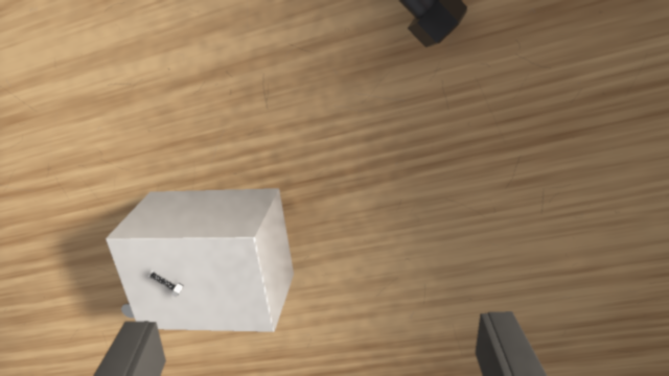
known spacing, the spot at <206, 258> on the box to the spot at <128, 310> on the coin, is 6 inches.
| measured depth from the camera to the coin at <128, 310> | 16 inches |
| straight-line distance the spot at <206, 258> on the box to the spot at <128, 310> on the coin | 6 inches |
